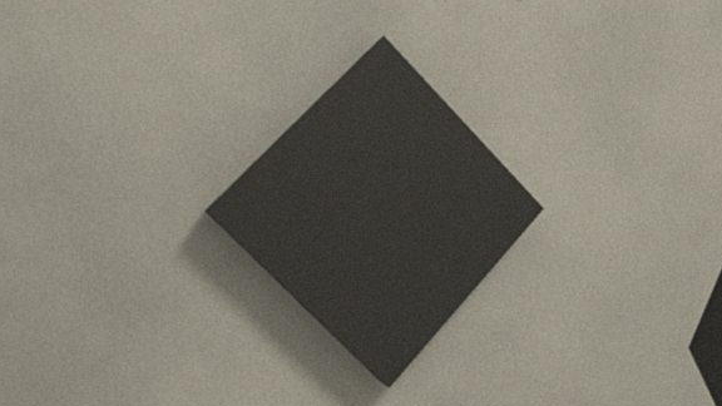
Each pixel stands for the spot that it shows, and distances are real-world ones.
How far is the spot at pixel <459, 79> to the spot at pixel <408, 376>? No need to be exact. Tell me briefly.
Just about 2 inches.
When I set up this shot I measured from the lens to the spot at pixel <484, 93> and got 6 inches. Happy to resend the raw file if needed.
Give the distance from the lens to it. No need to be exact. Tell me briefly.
According to the information above, 6 inches.
